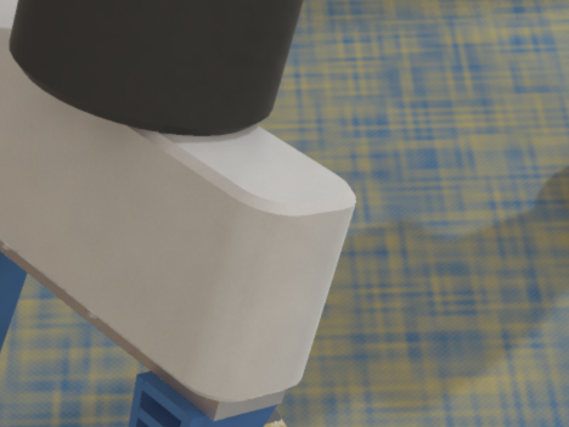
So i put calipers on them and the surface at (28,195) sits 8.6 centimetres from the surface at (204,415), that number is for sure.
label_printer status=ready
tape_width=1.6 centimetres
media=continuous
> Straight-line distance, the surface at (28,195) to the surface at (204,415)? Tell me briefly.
From what you told me, 8.6 centimetres.
